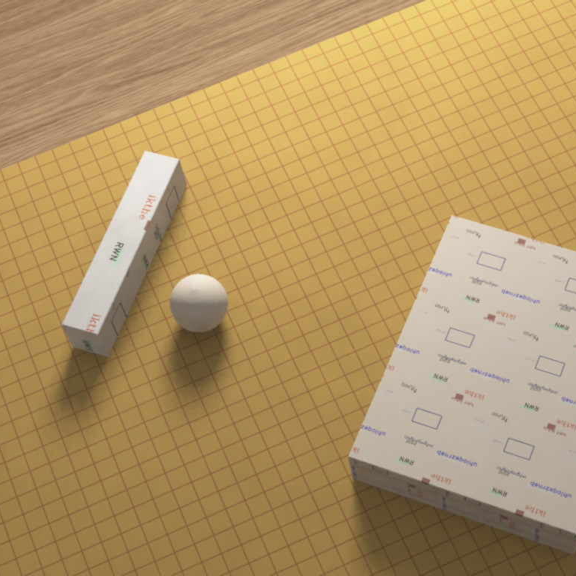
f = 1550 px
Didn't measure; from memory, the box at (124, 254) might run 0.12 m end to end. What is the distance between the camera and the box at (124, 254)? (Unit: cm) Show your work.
True size ≈ 20.7 cm
Edge pixels: (81, 348), (169, 157)
Size in the image = √((169 - 81)² + (348 - 157)²) = 210 px
Distance = focal length · true size / size in the image = 1550 · 20.7 / 210 = 152.8 cm
